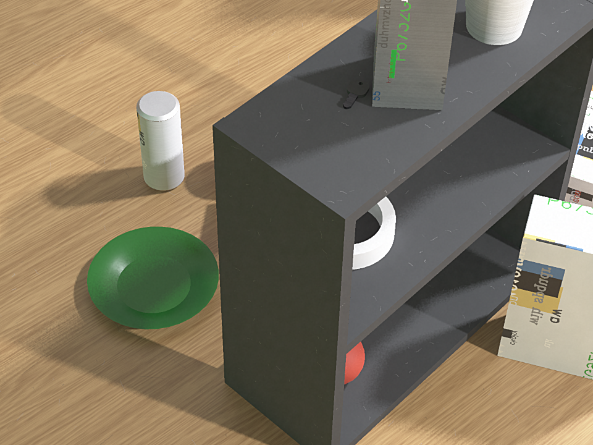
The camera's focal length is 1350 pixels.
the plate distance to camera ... 165 centimetres
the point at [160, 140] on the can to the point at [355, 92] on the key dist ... 47 centimetres
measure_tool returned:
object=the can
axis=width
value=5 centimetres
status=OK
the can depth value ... 162 centimetres
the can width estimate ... 5 centimetres
